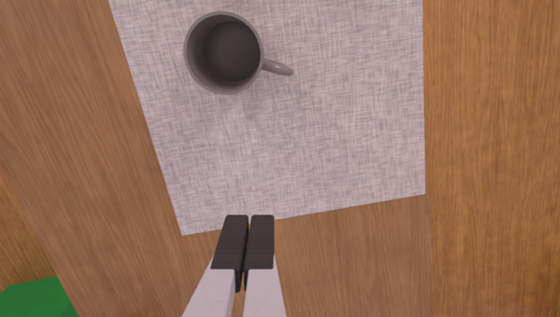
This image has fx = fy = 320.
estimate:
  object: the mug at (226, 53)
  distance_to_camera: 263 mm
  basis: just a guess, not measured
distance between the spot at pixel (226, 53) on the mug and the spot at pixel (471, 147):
1320 mm.
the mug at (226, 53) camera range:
392 mm.
